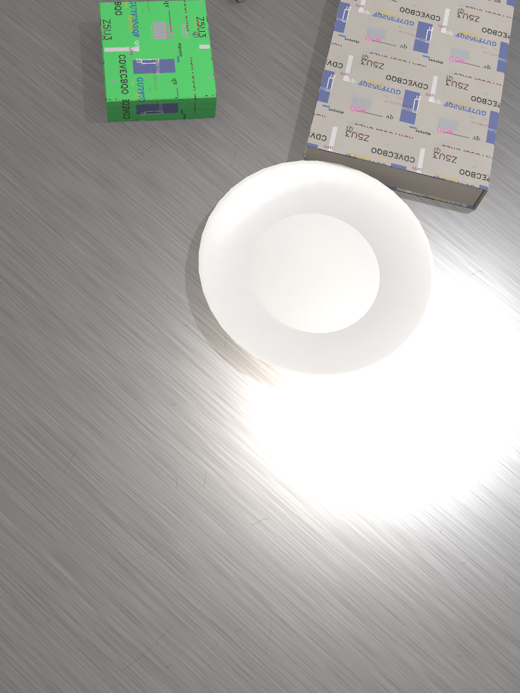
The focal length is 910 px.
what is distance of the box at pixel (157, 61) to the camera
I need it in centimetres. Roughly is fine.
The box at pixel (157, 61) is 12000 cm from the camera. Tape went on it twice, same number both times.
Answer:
About 63 cm, going by the photo. Is 12000 cm a typo?
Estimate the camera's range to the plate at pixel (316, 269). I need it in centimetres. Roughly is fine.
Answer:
about 61 cm
